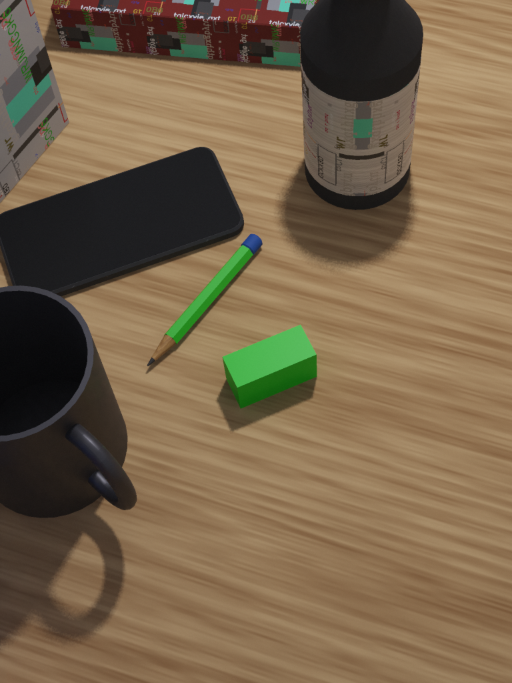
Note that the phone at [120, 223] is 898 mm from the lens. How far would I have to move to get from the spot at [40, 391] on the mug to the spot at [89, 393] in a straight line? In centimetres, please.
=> around 14.5 cm
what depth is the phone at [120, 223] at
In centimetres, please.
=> 89.8 cm
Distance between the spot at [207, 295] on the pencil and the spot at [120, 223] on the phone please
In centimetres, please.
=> around 10 cm
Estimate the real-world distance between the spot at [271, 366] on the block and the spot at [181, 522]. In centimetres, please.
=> around 12.6 cm
